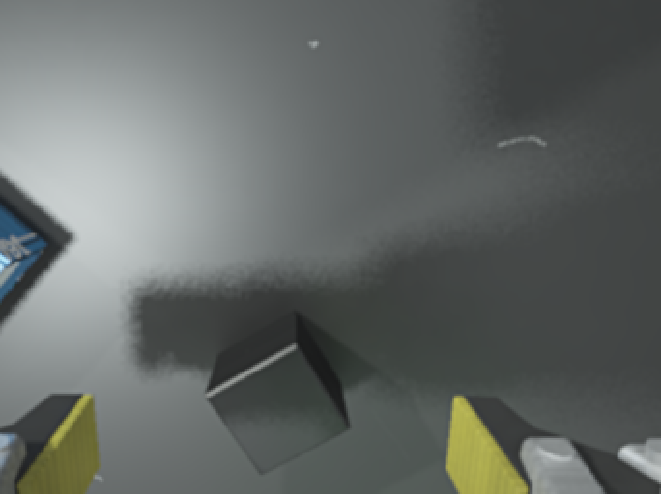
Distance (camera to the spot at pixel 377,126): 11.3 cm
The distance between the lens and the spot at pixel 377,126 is 11.3 cm.
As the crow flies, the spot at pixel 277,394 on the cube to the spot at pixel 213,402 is 1.3 cm.
